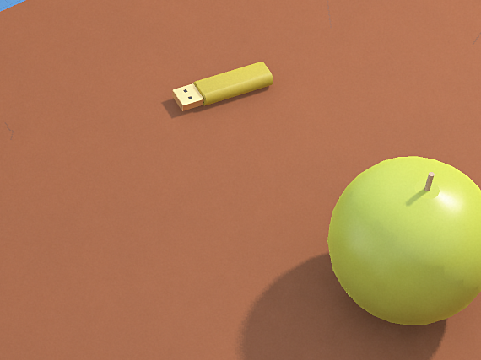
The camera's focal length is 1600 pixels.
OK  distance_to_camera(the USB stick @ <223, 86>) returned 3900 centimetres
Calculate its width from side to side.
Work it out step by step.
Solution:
3900 centimetres can't be right, so I'll go by the picture.
Distance ≈ 81.3 cm
Endpoints: (218, 74), (226, 99)
Span in pixels = √((226 − 218)² + (99 − 74)²) = 26 px
Physical span = distance × span in pixels / focal length = 81.3 × 26 / 1600 = 1.3 cm
